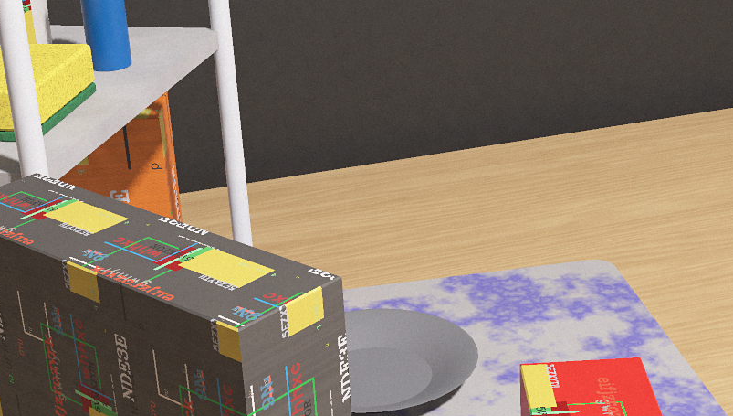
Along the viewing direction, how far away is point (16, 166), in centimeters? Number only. 77.7
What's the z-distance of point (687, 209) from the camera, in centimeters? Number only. 132
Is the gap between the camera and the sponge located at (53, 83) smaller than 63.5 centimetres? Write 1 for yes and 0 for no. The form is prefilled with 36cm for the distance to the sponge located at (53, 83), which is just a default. 0.
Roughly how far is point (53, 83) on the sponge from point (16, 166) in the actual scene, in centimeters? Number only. 7.3
